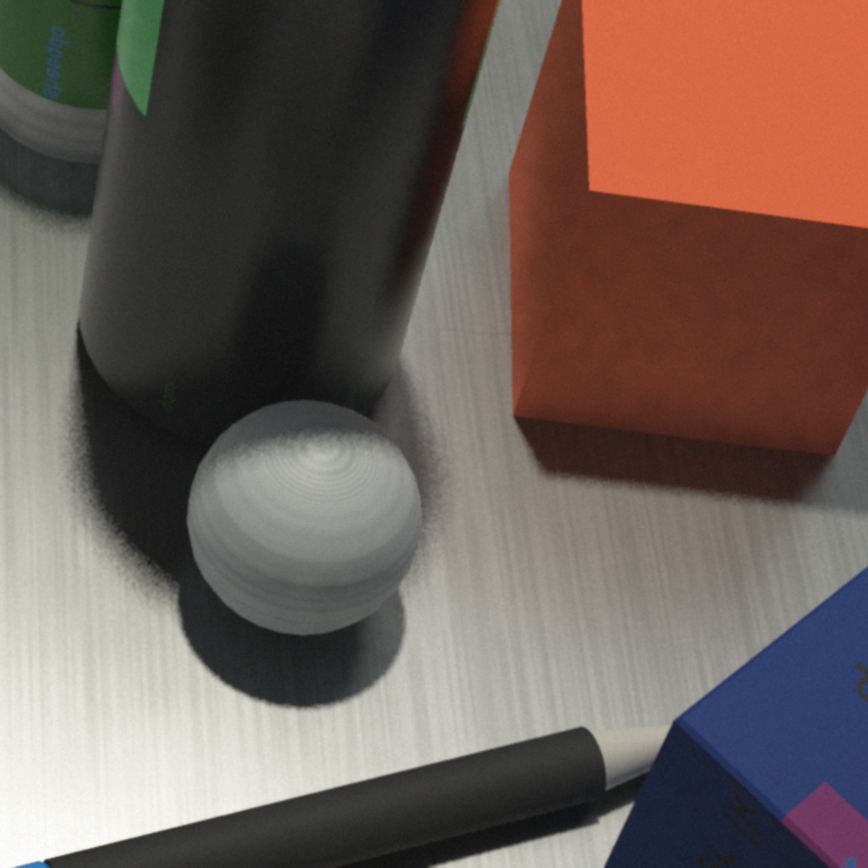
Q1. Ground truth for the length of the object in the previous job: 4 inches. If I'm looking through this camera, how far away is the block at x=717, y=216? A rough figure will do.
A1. Approx. 19 inches

